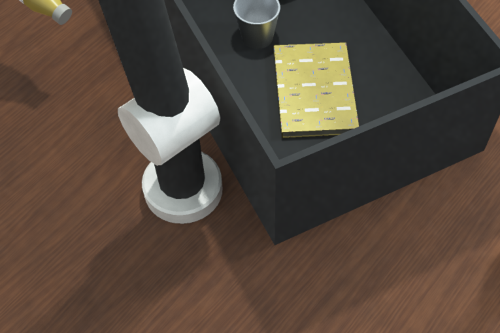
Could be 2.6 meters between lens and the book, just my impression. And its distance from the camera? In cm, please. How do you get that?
True span ≈ 13.0 cm
Edges: (278, 92), (352, 86)
Apparent span = √((352 - 278)² + (92 - 86)²) = 74 px
Focal length ≈ 750 px
Distance = focal length · true span / apparent span = 750 · 13.0 / 74 = 131.8 cm
